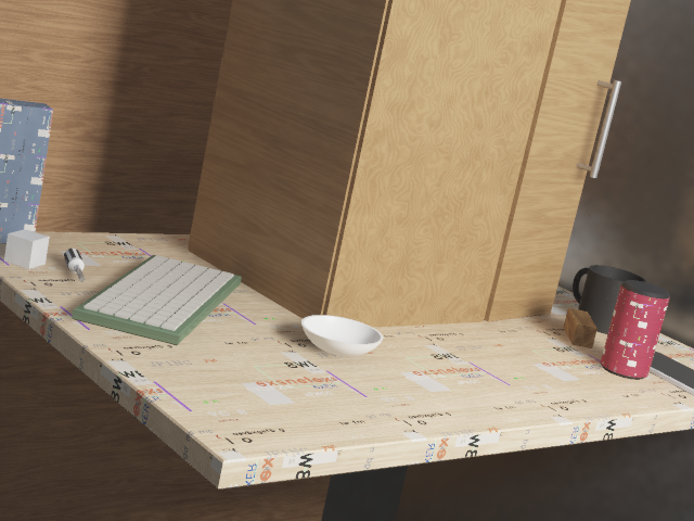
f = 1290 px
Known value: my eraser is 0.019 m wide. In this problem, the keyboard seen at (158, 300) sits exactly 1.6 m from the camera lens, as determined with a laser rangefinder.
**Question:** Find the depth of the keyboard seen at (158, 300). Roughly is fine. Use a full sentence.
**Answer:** The distance from the camera to the keyboard seen at (158, 300) is 1.6 m.

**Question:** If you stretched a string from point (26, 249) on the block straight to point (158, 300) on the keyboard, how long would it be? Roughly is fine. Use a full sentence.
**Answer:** A straight line from point (26, 249) on the block to point (158, 300) on the keyboard would be 0.2 m long.

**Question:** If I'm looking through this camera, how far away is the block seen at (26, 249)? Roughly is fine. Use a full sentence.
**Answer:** The block seen at (26, 249) has a depth from the camera of 1.7 m.

